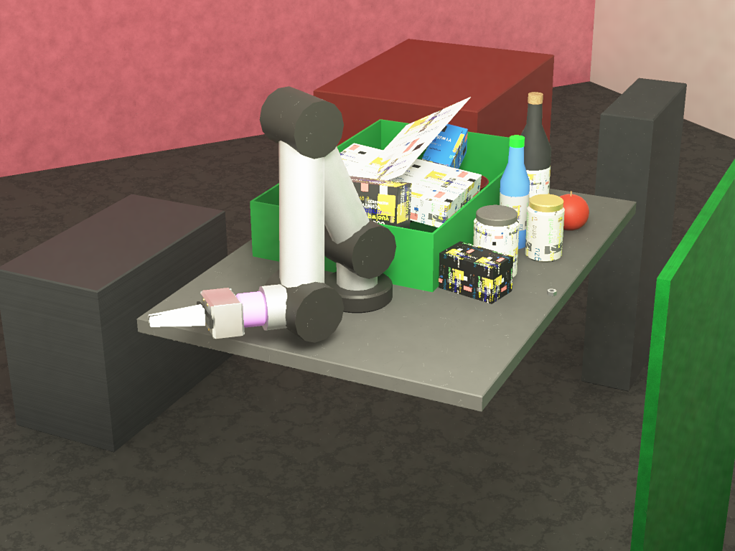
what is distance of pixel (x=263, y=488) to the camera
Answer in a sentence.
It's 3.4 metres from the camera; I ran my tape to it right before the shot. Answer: Pixel (x=263, y=488) is at a depth of 3.4 metres.
